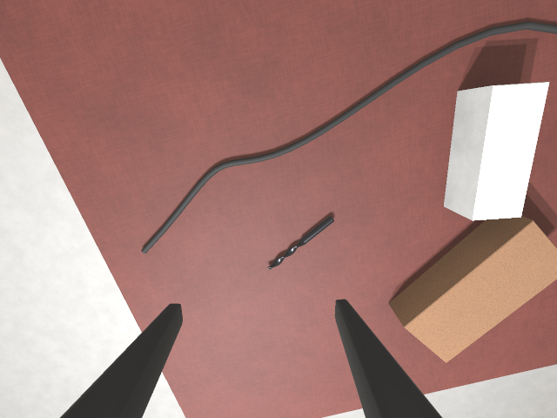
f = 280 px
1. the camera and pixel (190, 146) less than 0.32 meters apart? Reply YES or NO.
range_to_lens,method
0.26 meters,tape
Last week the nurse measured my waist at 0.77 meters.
YES.
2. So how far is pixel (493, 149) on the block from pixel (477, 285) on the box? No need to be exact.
Roughly 0.13 meters.
